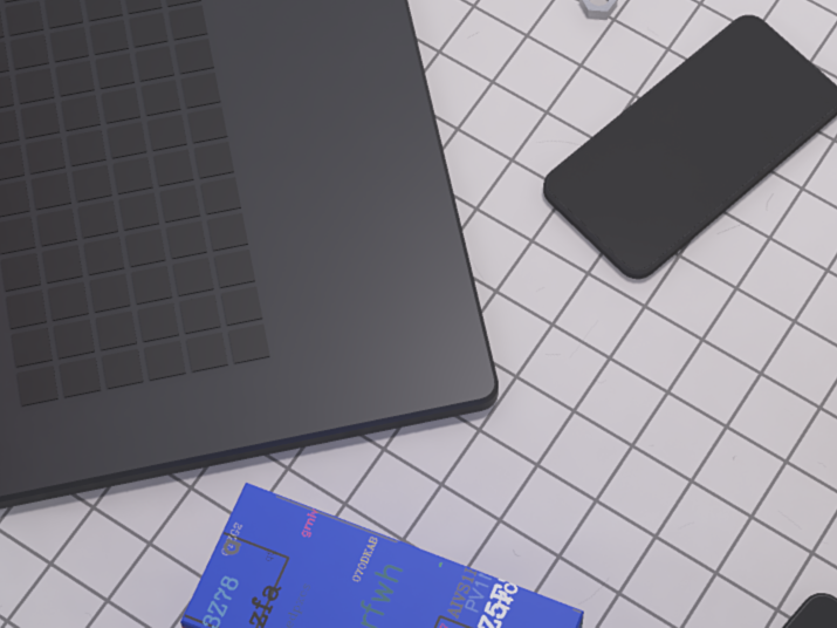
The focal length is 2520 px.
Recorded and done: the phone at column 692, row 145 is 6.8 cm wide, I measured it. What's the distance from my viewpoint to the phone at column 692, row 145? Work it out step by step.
Real size: about 6.8 cm (from the question)
Opposite edges: (648, 91), (739, 198)
Apparent size = sqrt((739 - 648)^2 + (198 - 91)^2) = 140 px
Distance = focal length * real size / apparent size = 2520 * 6.8 / 140 = 122.4 cm
